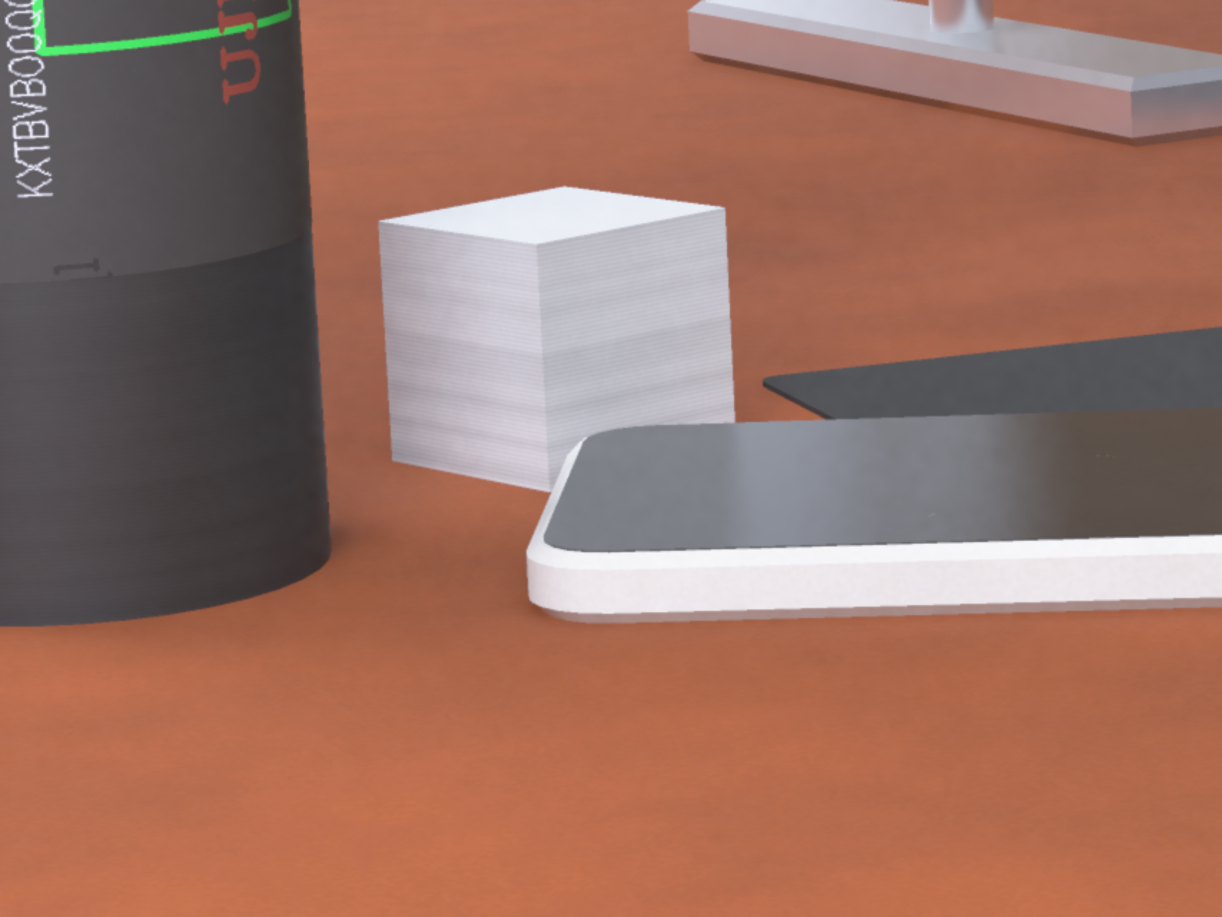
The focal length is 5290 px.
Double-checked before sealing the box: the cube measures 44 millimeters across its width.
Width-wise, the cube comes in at 44 millimeters.
